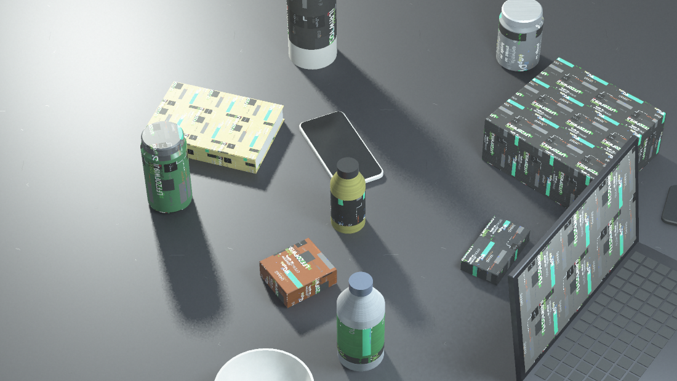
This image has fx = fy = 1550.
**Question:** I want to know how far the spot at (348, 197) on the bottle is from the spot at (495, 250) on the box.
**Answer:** 0.21 m

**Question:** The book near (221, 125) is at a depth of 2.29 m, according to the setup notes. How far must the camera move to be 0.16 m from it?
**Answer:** 2.13 m

